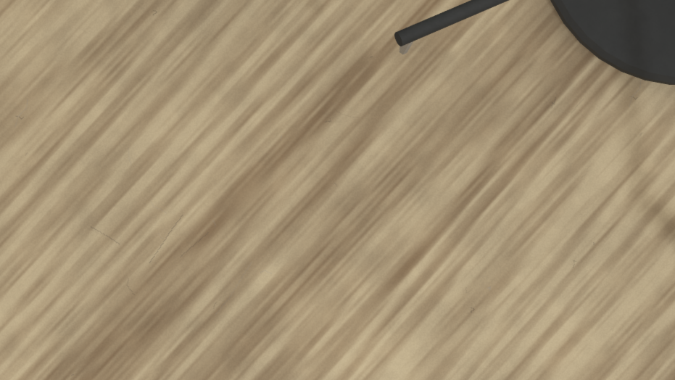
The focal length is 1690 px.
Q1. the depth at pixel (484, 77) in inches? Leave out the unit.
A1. 35.2

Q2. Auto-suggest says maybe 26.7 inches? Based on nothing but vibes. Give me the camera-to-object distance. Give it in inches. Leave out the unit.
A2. 35.2

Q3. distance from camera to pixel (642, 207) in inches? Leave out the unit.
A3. 35.2

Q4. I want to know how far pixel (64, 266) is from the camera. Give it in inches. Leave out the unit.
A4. 34.9

